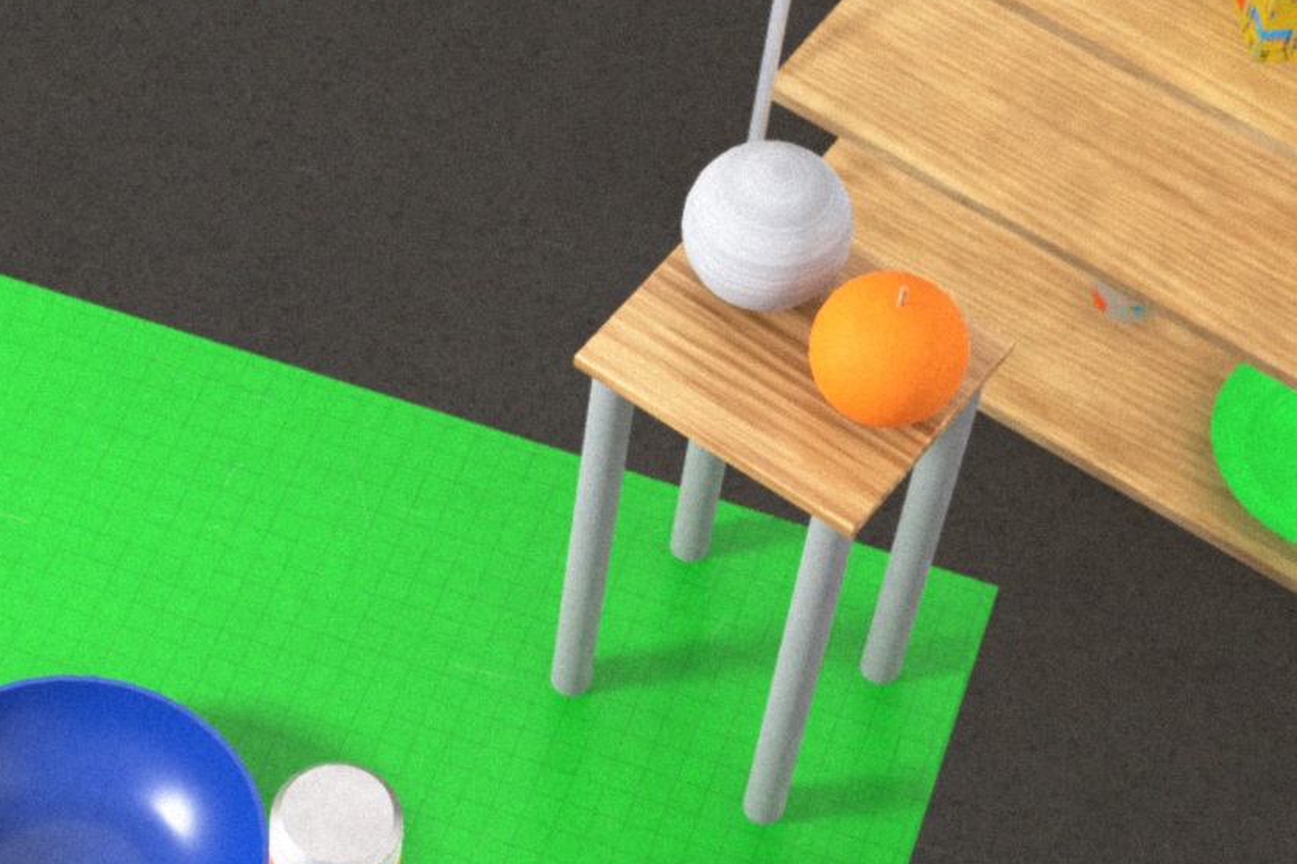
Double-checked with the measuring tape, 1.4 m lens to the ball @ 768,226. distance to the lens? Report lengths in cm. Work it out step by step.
Distance = 140.0 cm (from the question)
No estimate is needed, so the answer is 140.0 cm.
